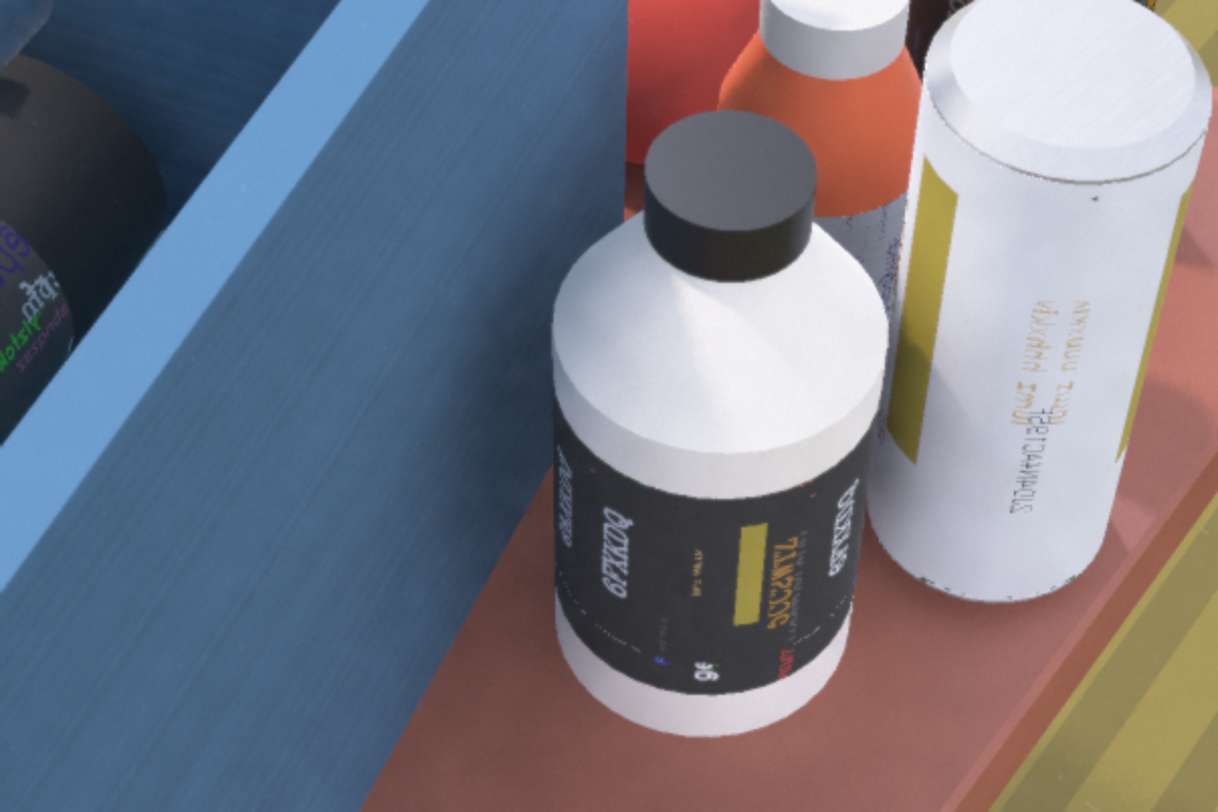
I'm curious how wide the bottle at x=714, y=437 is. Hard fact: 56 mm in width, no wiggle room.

56 mm

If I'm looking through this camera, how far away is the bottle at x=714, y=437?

approx. 420 mm

